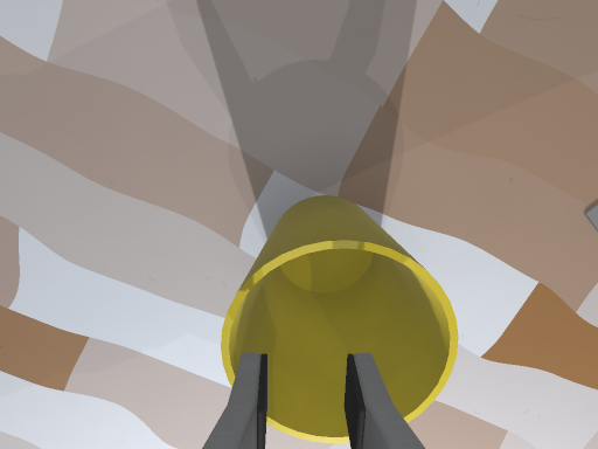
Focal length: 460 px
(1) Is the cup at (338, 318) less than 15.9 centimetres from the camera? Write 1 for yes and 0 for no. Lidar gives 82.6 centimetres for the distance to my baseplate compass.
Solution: 0
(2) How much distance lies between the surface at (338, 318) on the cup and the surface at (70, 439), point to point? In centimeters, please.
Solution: About 20.6 centimetres apart.
